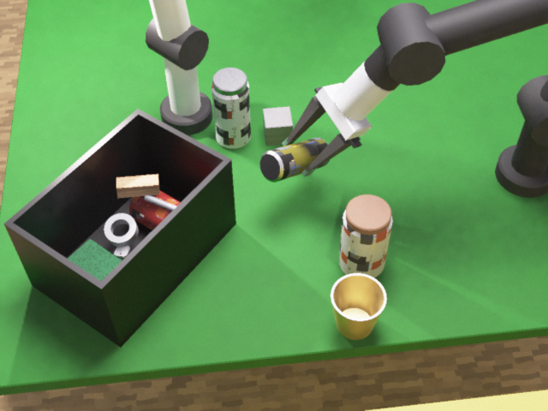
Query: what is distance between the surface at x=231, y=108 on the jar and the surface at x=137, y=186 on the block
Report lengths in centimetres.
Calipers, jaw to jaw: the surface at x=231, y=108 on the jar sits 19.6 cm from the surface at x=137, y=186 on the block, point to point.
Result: 19.6
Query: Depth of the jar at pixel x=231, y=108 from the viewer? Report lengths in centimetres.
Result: 116.5
